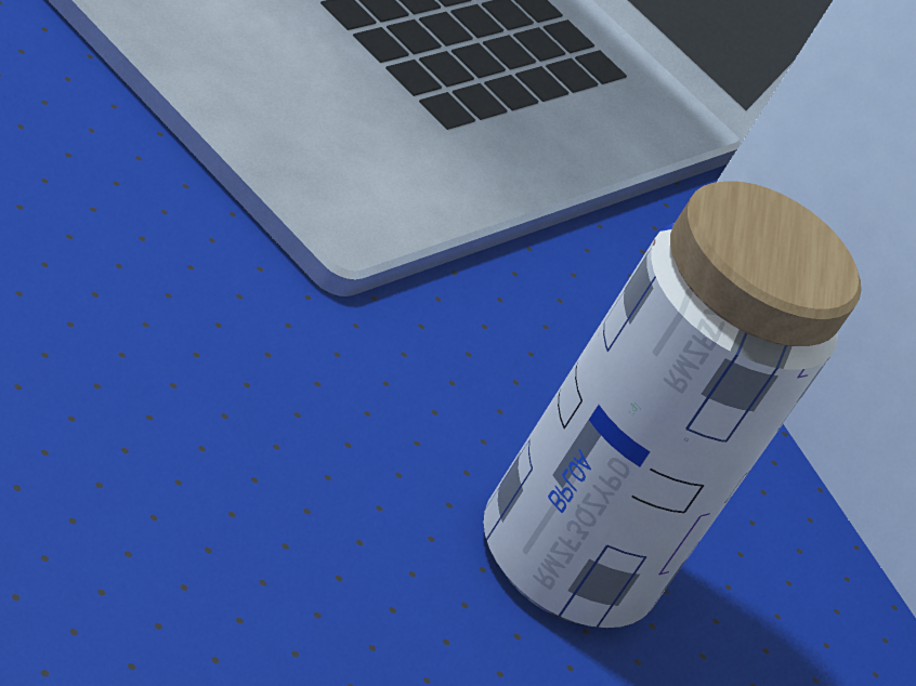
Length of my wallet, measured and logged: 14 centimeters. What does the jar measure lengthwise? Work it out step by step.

Depth ~ 80.2 cm
Edges: (528, 600), (806, 207)
Apparent size = sqrt((806 - 528)**2 + (600 - 207)**2) = 481 px
Focal length ~ 2690 px
True size = depth * apparent size / focal length = 80.2 * 481 / 2690 = 14.3 cm
